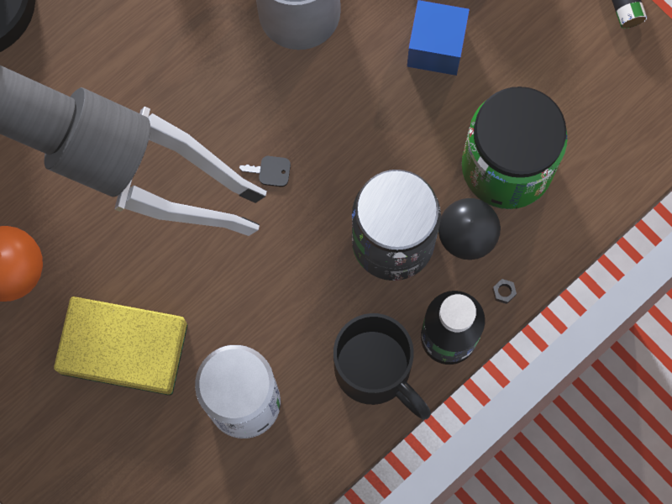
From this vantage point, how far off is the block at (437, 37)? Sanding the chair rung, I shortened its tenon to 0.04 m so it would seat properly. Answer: 1.36 m
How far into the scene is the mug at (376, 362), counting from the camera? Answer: 1.33 m
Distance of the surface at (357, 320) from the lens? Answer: 1.27 m
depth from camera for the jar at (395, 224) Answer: 1.25 m
